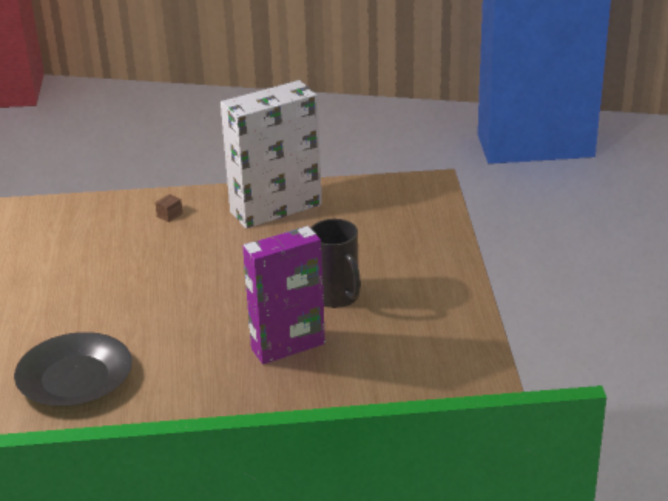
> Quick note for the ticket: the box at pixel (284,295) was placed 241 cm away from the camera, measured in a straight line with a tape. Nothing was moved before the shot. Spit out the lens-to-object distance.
241 cm
